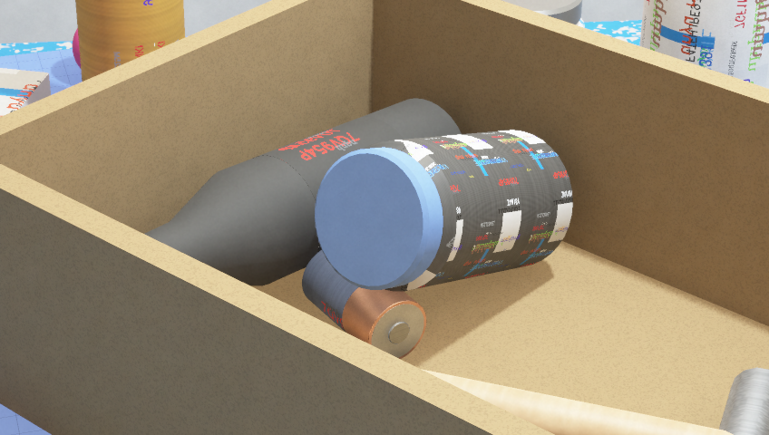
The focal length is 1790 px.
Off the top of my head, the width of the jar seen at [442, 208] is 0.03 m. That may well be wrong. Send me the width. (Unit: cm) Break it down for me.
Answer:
Depth ≈ 83.9 cm
Edge pixels: (428, 137), (458, 279)
Span in pixels = √((458 − 428)² + (279 − 137)²) = 145 px
Physical span = depth × span in pixels / focal length = 83.9 × 145 / 1790 = 6.8 cm
